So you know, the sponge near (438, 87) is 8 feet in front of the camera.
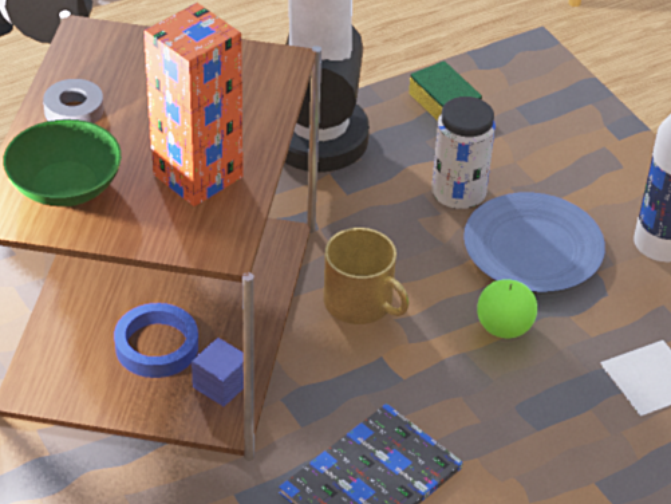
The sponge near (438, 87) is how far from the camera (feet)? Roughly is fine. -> 8 feet
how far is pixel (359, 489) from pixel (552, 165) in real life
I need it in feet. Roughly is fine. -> 2 feet
